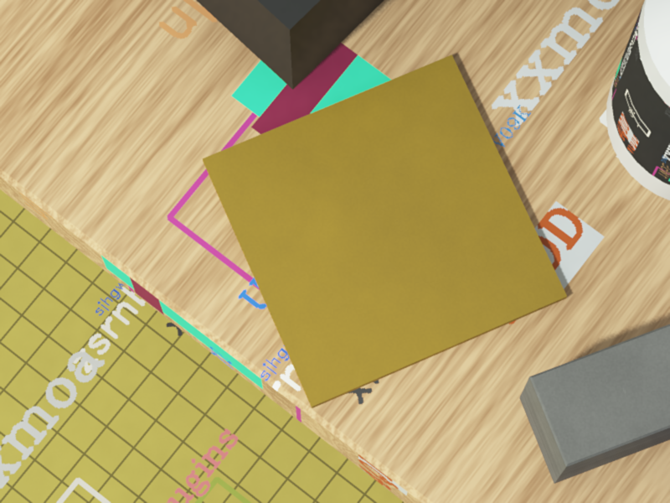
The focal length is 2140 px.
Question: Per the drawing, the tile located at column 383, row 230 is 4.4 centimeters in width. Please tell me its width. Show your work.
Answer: Actual size ≈ 4.4 cm, as given
So the width is 4.4 cm.
